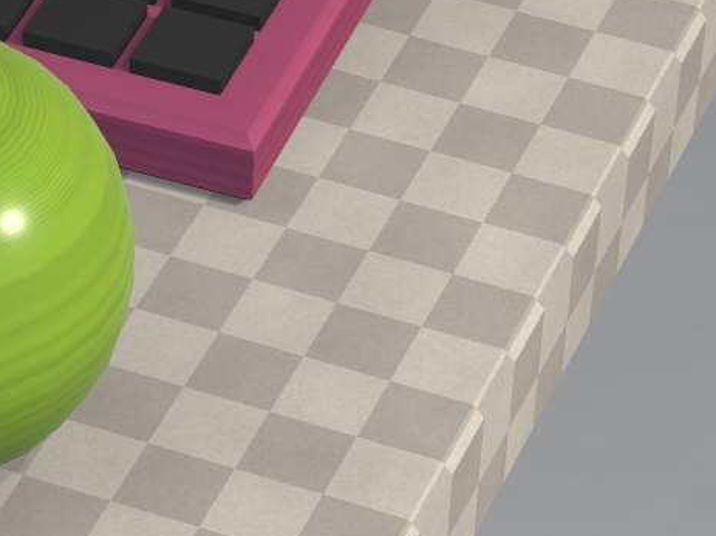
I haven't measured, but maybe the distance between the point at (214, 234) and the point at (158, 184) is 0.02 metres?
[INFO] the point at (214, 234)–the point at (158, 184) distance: 0.016 metres.
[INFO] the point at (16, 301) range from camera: 0.643 metres.
